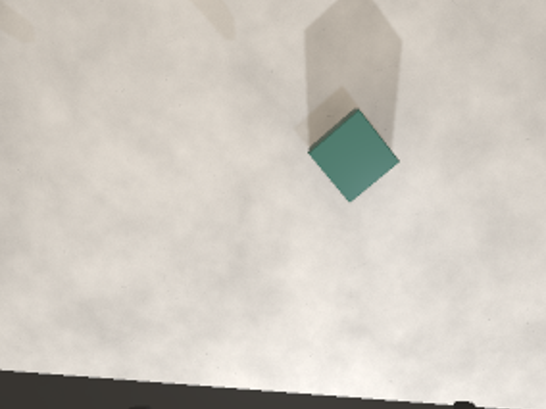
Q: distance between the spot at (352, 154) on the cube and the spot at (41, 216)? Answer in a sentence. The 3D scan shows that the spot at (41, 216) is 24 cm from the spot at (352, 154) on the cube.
You said it's 24 cm.
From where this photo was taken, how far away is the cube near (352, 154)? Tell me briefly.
33.2 cm.
